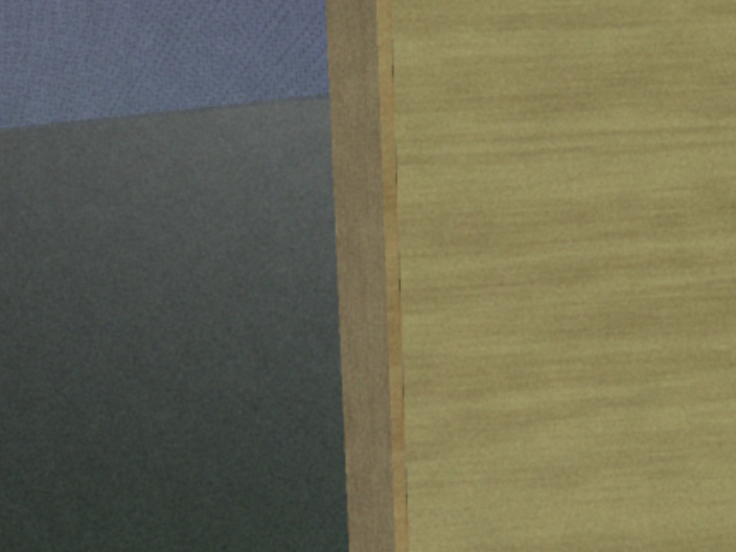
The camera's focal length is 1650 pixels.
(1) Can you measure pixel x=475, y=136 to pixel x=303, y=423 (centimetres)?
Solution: 76.4 cm
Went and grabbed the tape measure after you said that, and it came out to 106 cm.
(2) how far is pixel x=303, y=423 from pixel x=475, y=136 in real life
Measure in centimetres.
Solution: 106 cm
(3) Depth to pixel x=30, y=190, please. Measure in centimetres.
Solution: 151.6 cm
